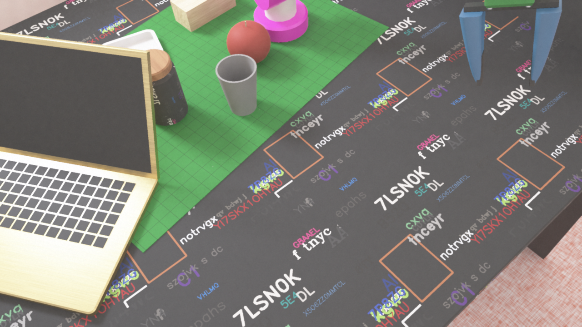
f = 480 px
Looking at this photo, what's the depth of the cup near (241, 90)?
0.762 meters
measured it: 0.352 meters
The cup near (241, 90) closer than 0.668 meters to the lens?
yep
